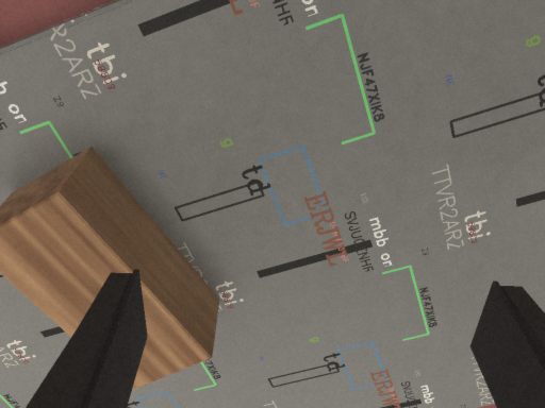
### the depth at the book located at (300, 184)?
13 centimeters from the camera.

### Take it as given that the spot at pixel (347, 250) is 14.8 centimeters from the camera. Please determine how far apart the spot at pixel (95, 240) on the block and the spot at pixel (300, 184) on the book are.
Straight line: 5.5 centimeters.

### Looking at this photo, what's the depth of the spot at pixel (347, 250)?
It's 14.8 centimeters.

